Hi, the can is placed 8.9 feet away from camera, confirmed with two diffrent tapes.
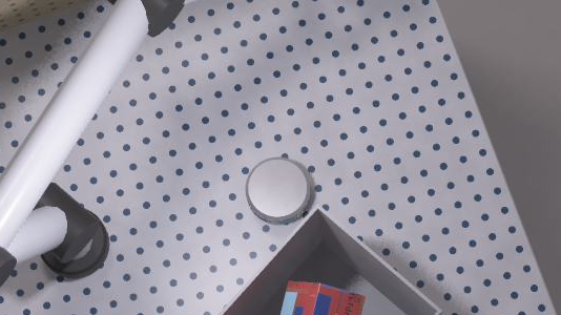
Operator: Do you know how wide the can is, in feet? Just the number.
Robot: 0.3
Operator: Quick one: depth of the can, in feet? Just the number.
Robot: 8.9
